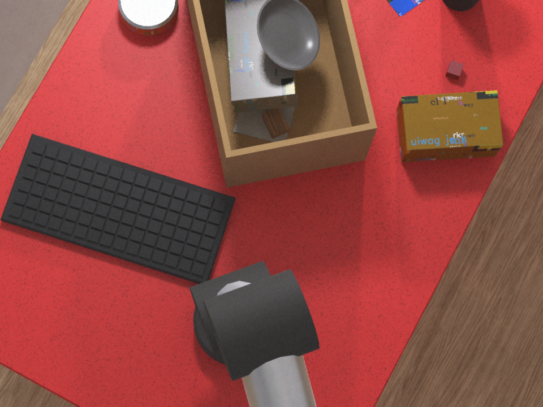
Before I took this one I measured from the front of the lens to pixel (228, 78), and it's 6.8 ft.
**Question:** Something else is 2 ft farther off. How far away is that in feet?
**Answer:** That would be 8.8 ft.

